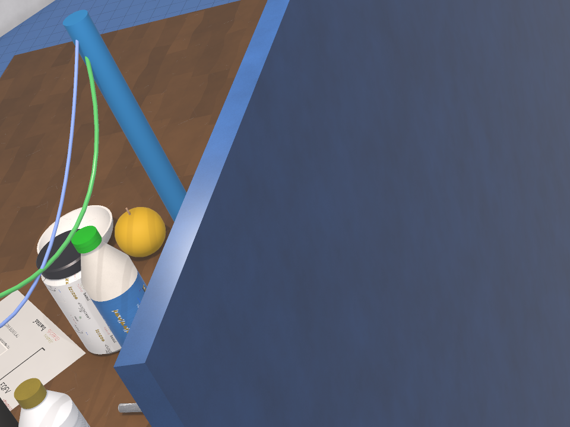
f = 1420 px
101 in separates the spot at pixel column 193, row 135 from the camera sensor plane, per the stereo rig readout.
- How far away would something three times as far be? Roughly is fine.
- 303 in
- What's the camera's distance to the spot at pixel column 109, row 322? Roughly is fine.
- 81 in
